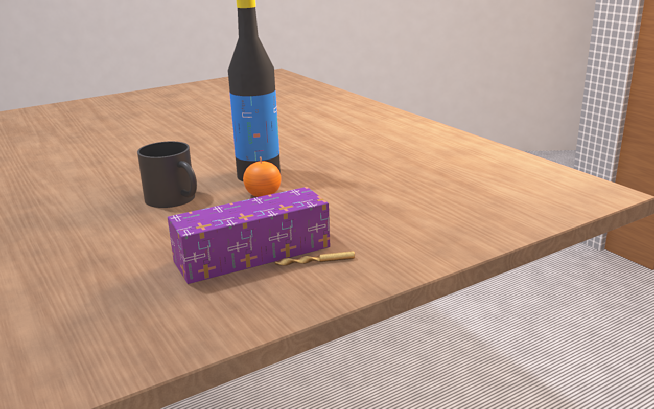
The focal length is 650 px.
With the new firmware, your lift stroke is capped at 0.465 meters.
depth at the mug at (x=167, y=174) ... 0.997 meters
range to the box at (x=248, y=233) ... 0.814 meters
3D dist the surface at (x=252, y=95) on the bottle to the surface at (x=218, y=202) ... 0.179 meters
